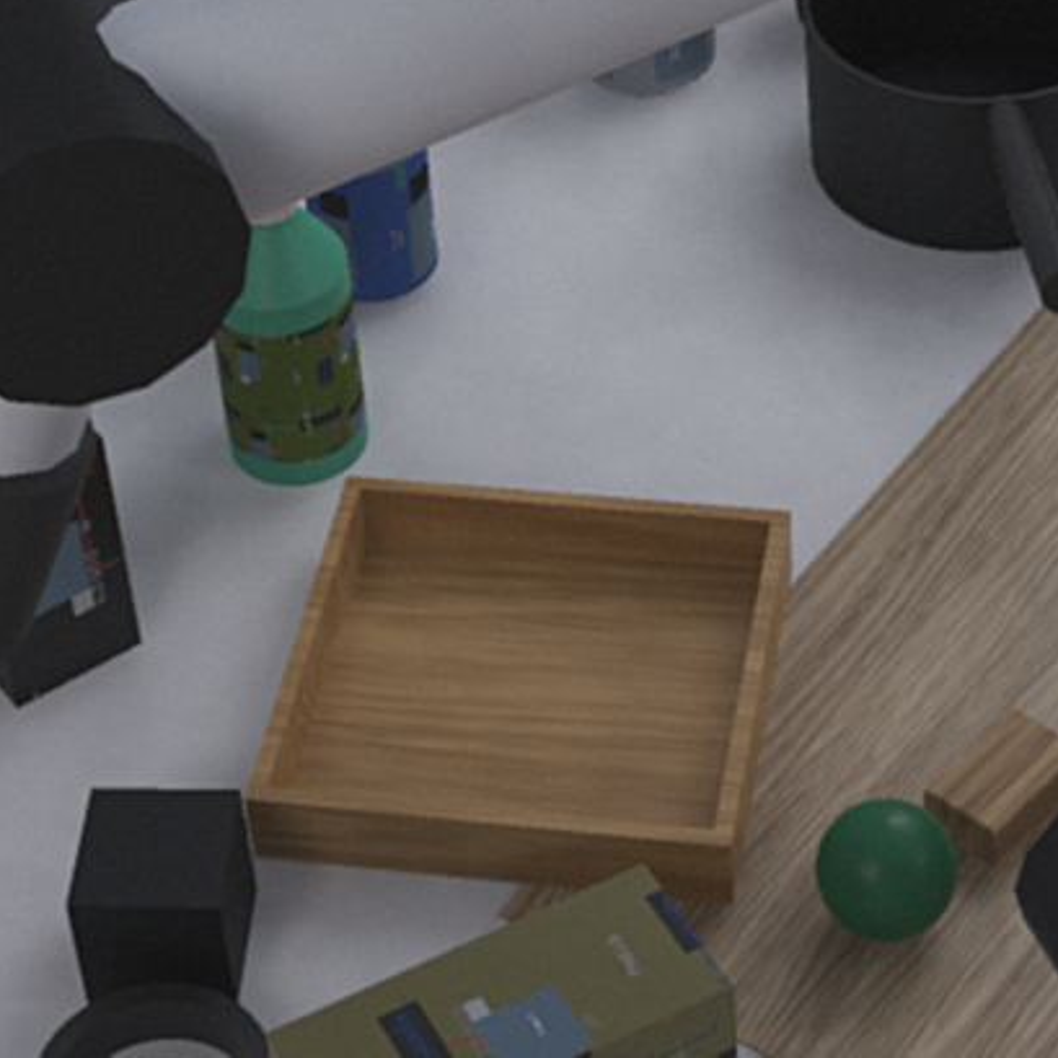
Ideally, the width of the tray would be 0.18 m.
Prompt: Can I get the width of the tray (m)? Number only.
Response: 0.21

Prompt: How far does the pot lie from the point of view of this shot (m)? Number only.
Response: 1.89

